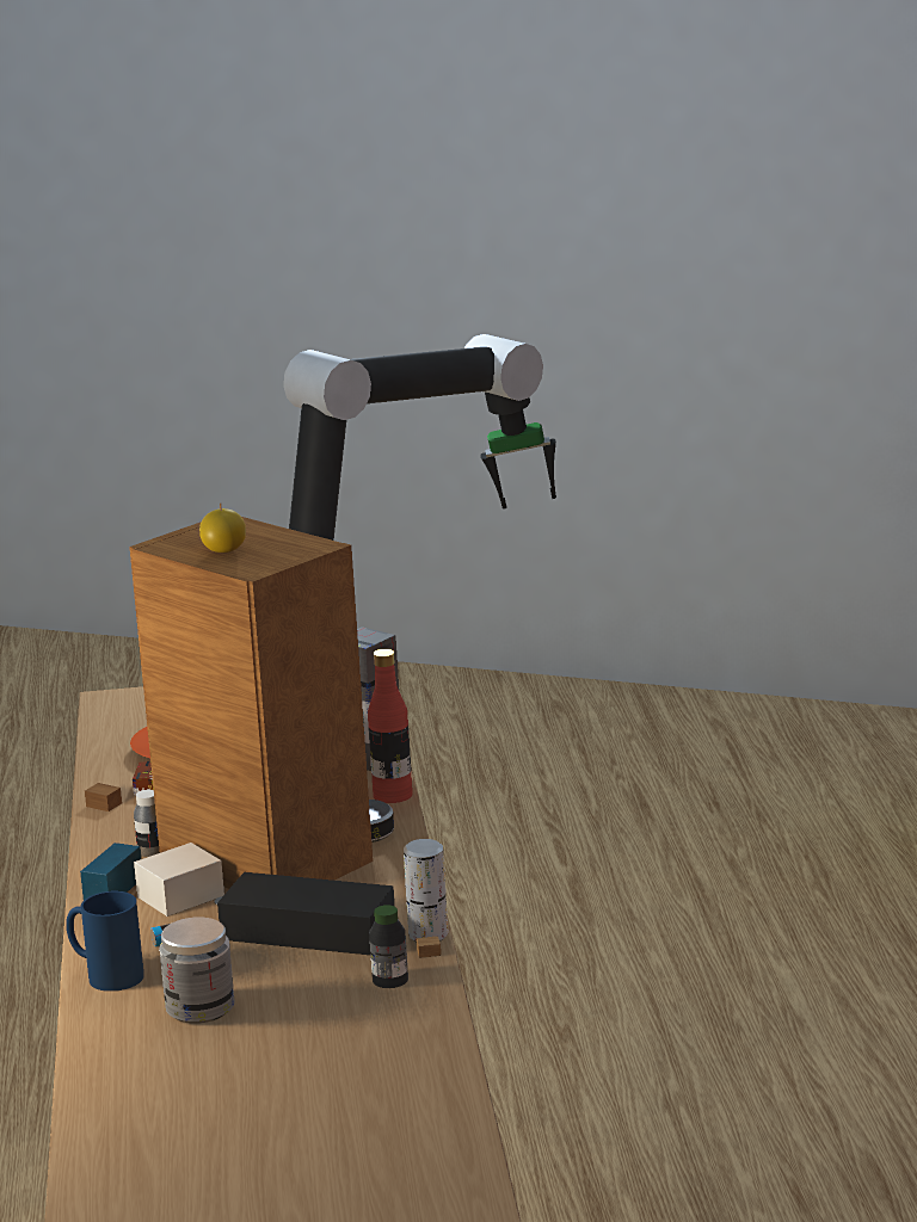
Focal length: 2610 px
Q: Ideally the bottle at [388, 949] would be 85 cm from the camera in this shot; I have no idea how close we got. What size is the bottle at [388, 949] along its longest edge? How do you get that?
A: Distance ≈ 336.5 cm
Opposite edges: (385, 906), (390, 987)
Apparent size = sqrt((390 - 385)^2 + (987 - 906)^2) = 81 px
Actual size = distance * apparent size / focal length = 336.5 * 81 / 2610 = 10.4 cm
